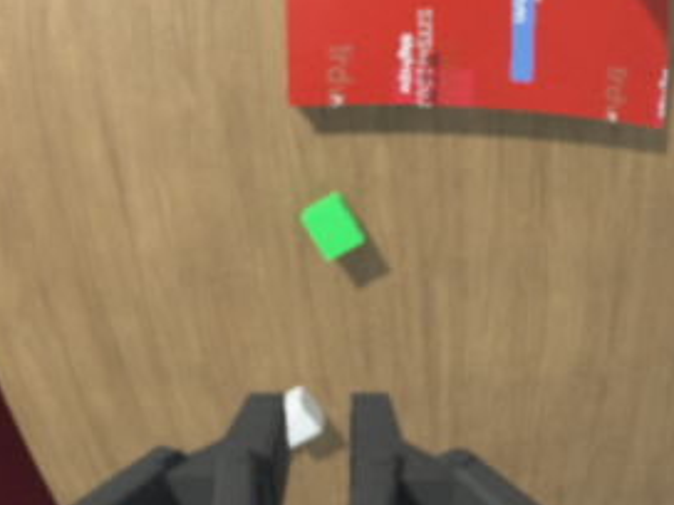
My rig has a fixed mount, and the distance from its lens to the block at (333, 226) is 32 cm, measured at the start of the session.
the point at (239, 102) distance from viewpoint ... 32.4 cm
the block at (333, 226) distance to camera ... 32 cm
